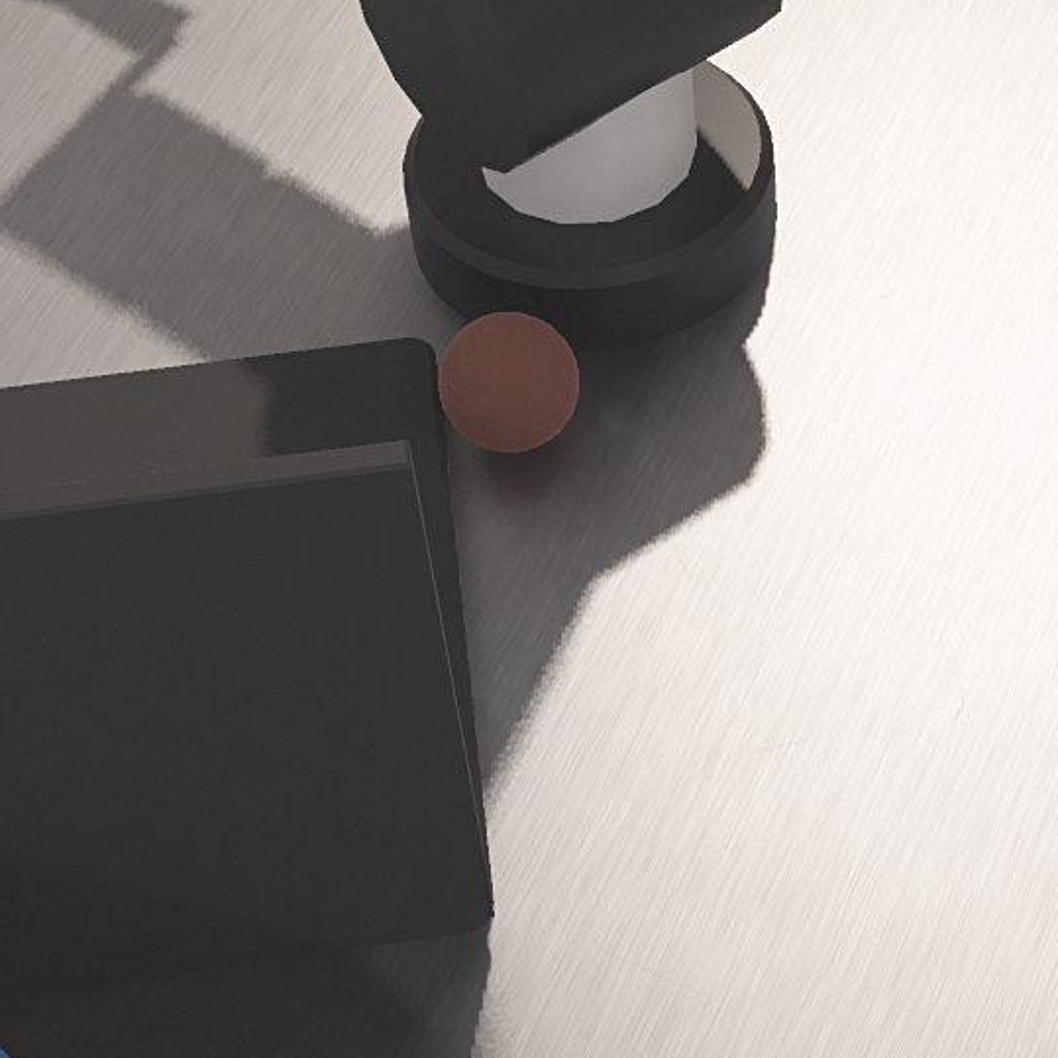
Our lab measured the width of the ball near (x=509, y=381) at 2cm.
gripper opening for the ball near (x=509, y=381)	2cm.
